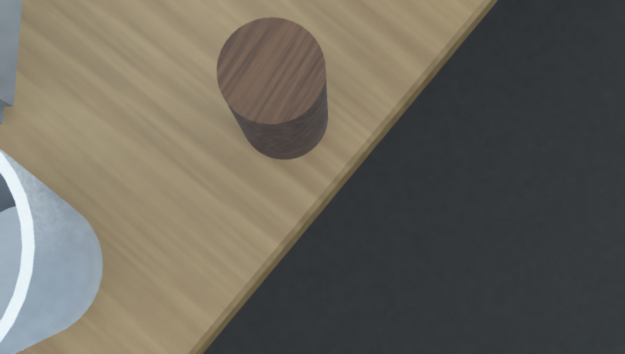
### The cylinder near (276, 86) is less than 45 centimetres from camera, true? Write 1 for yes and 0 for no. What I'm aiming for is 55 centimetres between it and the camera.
1

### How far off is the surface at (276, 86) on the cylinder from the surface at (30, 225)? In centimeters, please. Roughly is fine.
I get 8 centimetres.

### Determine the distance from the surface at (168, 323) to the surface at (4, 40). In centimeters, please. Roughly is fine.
Somewhere around 12 centimetres.

